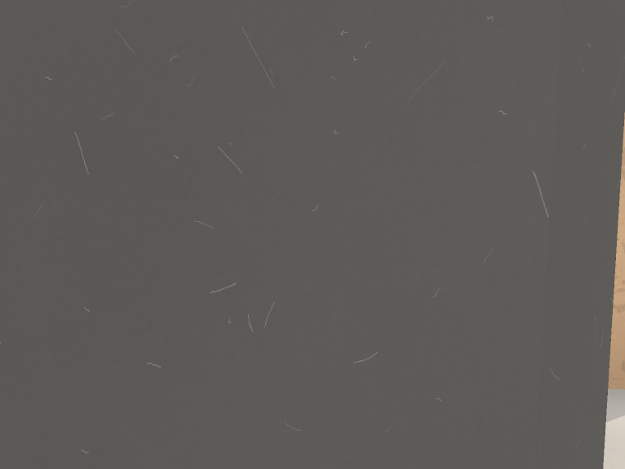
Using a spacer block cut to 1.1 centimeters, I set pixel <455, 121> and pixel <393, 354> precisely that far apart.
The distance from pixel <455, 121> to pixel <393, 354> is 1.1 centimeters.
